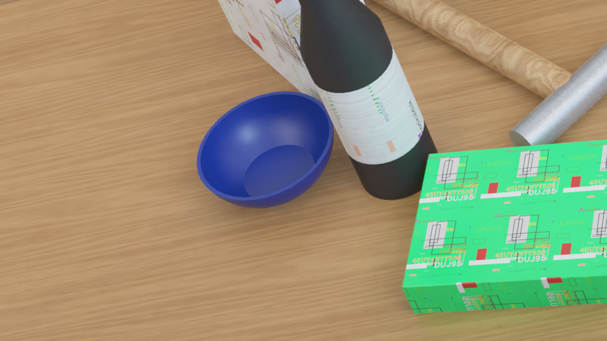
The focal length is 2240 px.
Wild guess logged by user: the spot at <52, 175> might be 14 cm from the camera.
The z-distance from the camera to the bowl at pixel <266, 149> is 169 cm.
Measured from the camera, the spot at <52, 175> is 176 cm away.
